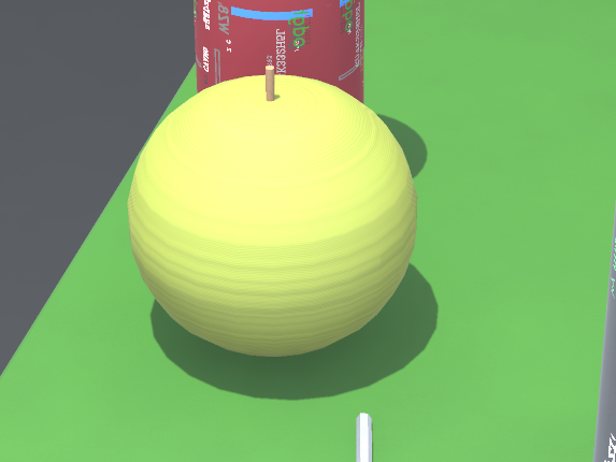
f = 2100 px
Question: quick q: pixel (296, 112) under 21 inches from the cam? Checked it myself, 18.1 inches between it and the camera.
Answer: yes

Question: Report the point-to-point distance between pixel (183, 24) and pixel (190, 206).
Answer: I get 46.8 inches.

